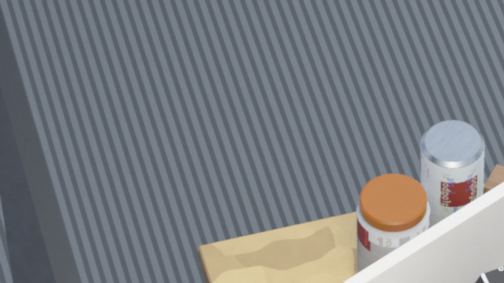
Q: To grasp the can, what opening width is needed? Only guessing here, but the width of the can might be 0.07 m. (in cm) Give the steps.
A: Depth ≈ 328.6 cm
Endpoints: (420, 174), (483, 174)
Span in the image = 483 - 420 = 63 px
Focal length ≈ 3170 px
True span = depth * span in the image / focal length = 328.6 * 63 / 3170 = 6.5 cm
